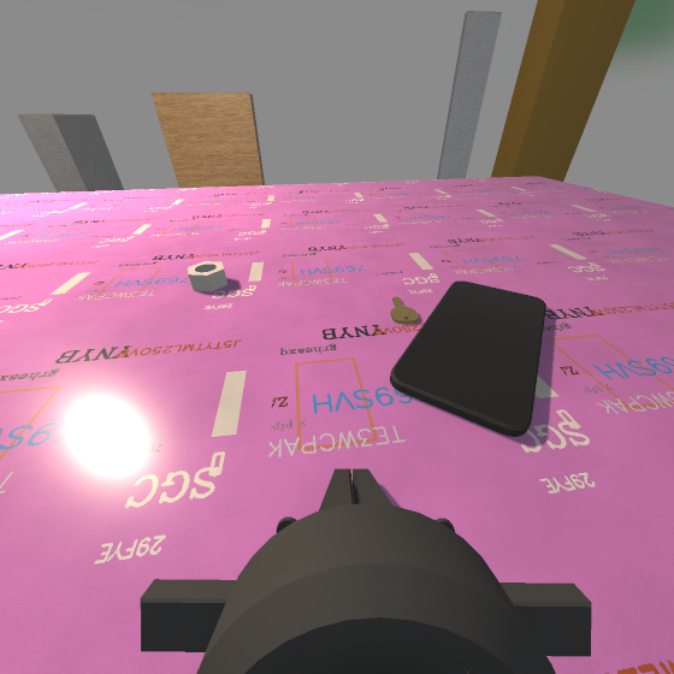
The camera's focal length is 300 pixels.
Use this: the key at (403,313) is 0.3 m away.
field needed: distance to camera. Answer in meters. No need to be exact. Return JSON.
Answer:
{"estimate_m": 0.3}
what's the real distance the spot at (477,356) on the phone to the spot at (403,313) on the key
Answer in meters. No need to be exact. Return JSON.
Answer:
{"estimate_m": 0.09}
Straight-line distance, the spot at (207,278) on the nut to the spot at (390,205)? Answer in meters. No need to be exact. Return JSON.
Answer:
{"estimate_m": 0.5}
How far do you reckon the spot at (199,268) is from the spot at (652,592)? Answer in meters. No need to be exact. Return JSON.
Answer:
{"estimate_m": 0.43}
